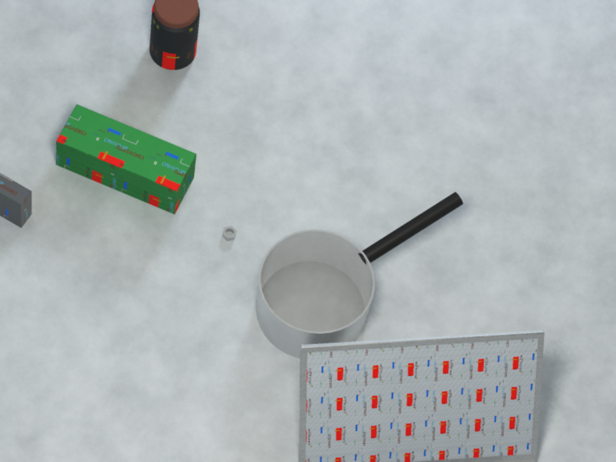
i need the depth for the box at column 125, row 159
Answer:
about 4.04m
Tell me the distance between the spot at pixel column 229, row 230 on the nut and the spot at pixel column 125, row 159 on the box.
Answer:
about 0.19m
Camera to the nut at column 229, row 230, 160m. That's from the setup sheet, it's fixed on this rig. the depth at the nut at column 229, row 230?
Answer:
160m can't be right. It looks like about 4.08m.
